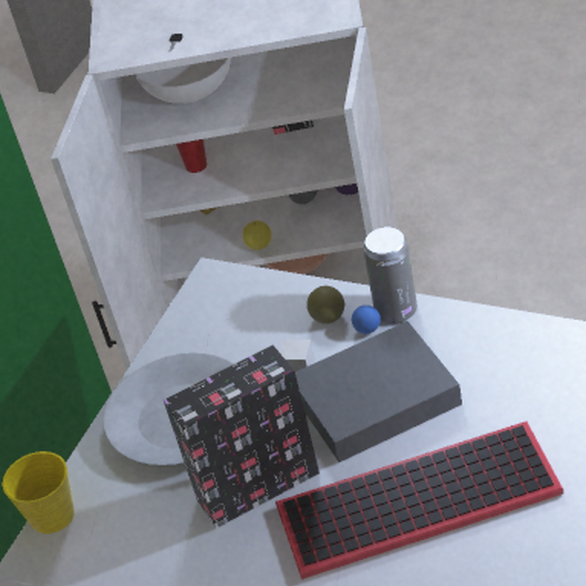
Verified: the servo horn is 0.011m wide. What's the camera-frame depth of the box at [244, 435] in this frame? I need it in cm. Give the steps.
Actual size ≈ 16.9 cm
Opposite edges: (185, 465), (303, 407)
Size in pixels = √((303 - 185)² + (465 - 407)²) = 131 px
Focal length ≈ 1500 px
Distance from the camera = focal length × actual size / size in pixels = 1500 × 16.9 / 131 = 193.5 cm
